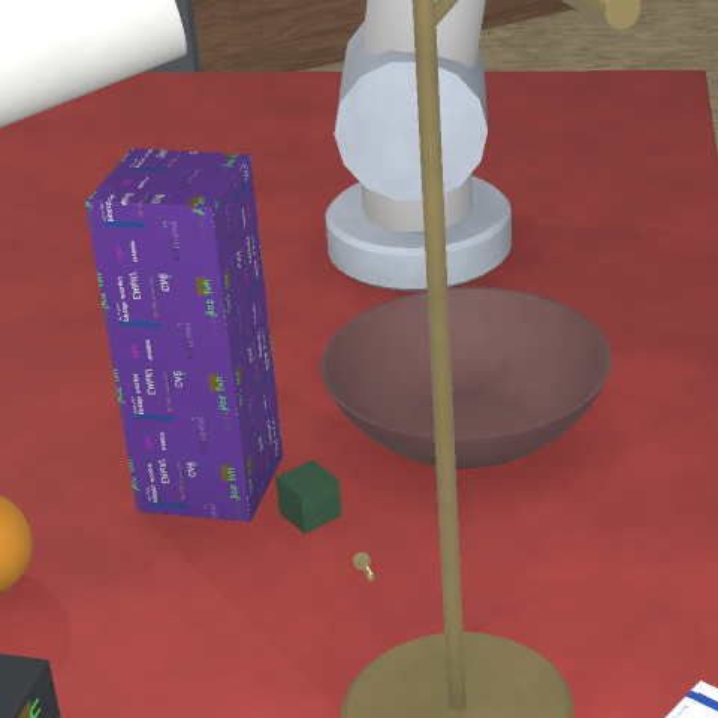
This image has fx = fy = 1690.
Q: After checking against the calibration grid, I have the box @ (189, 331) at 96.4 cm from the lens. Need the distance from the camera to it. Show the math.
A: Distance from the camera = 96.4 cm (from the question)
Answer: 96.4 cm
